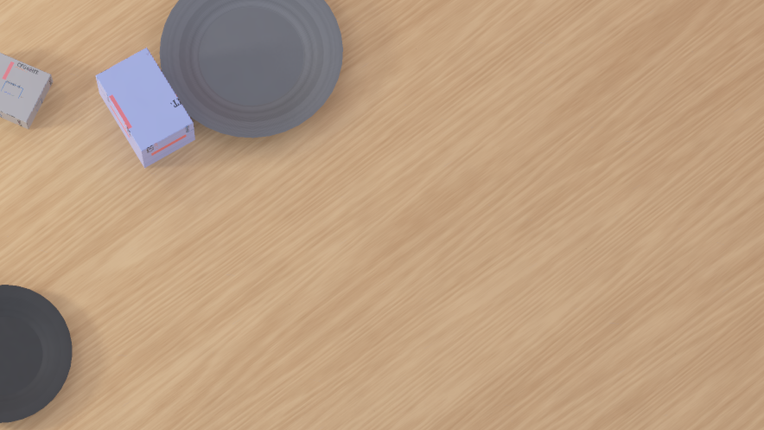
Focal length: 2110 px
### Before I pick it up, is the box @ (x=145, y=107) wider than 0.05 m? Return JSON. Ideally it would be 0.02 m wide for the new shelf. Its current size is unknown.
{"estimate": true}

